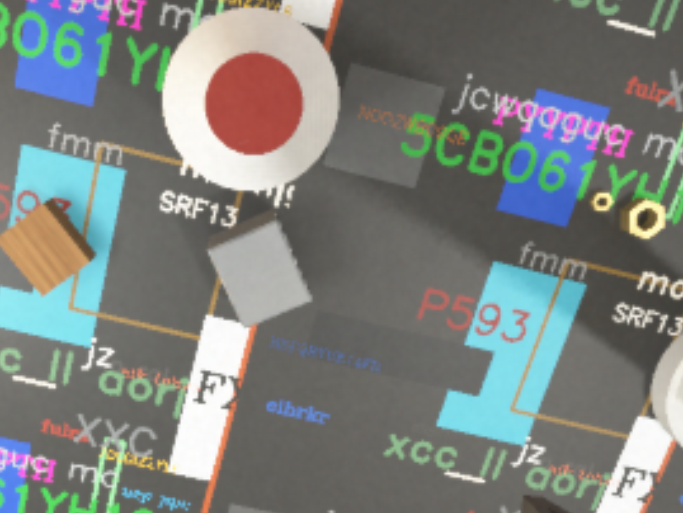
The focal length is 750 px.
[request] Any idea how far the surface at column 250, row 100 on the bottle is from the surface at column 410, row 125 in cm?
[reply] ~20.2cm
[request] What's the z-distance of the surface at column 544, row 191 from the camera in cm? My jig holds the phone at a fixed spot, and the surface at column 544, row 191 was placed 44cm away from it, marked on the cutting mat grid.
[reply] 44cm
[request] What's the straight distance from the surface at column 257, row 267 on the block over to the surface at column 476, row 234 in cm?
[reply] ~13.2cm
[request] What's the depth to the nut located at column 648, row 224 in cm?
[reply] ~44.8cm
